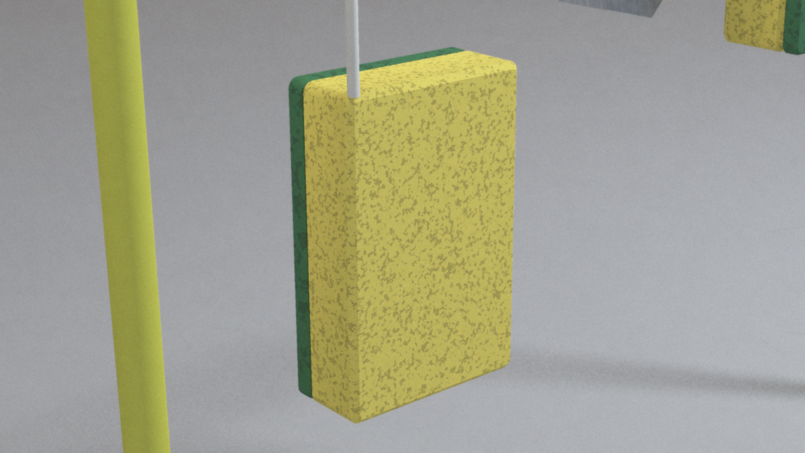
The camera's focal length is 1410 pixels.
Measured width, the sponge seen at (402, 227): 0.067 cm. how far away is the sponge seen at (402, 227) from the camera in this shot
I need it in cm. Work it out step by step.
0.067 cm can't be right, so I'll go by the picture.
Physical span ≈ 6.7 cm
Edges: (293, 239), (512, 231)
Span in the image = sqrt((512 - 293)^2 + (239 - 231)^2) = 219 px
Distance from the camera = focal length * physical span / span in the image = 1410 * 6.7 / 219 = 43.1 cm
